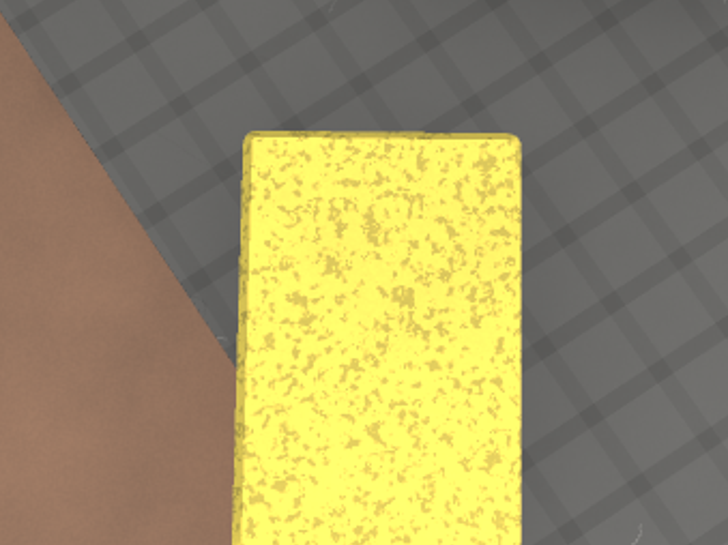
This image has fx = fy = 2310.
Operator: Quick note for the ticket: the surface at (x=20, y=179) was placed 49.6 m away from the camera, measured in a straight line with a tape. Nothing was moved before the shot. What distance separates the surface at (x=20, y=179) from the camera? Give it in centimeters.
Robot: About 49.6 cm, going by the photo. Is 49.6 m a typo?
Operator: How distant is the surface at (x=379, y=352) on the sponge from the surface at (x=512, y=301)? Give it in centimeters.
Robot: About 2.9 cm, straight-line.
